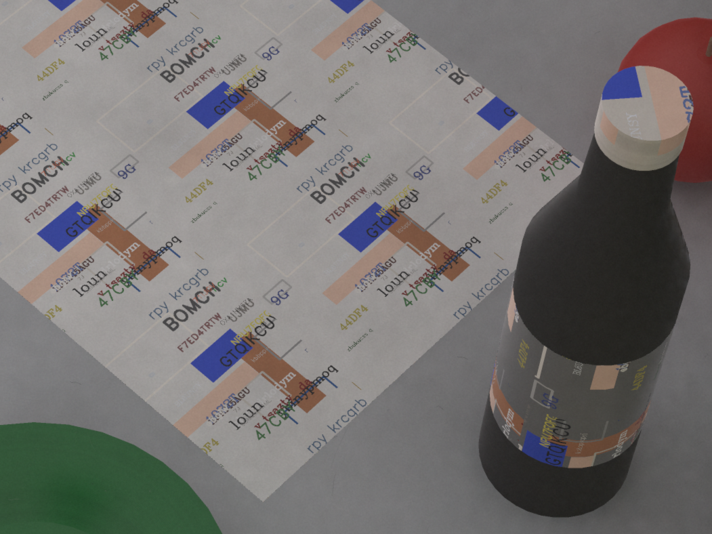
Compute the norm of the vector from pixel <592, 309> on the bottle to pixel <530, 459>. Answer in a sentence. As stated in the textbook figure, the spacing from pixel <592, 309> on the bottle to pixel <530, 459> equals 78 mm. It's 78 mm.
